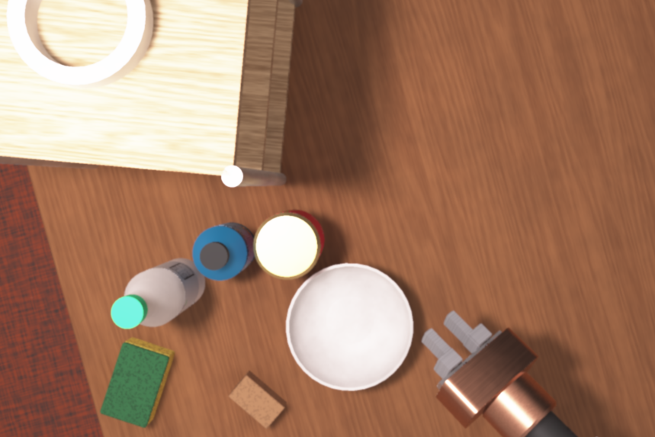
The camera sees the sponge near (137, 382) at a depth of 97 centimetres.
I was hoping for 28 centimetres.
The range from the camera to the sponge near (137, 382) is 97 centimetres.
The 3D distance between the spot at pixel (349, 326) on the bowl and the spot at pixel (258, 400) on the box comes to 14 centimetres.
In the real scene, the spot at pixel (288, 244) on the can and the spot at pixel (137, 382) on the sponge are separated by 26 centimetres, point to point.
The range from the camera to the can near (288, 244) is 88 centimetres.
